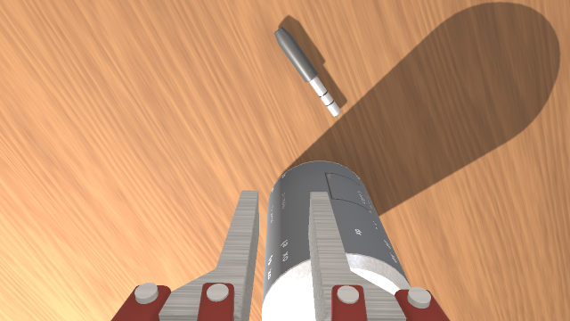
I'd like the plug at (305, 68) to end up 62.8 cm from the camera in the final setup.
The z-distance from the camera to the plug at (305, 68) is 22.1 cm.
